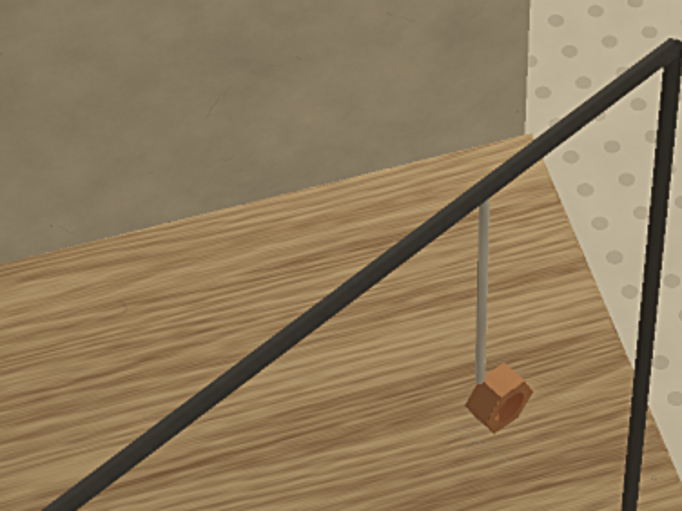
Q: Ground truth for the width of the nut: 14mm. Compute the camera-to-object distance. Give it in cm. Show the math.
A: Actual span ~ 1.4 cm (as stated)
Edge pixels: (481, 420), (519, 376)
Span in the image = sqrt((519 - 481)**2 + (420 - 376)**2) = 58 px
Focal length ~ 3130 px
Depth = focal length * actual span / span in the image = 3130 * 1.4 / 58 = 75.6 cm
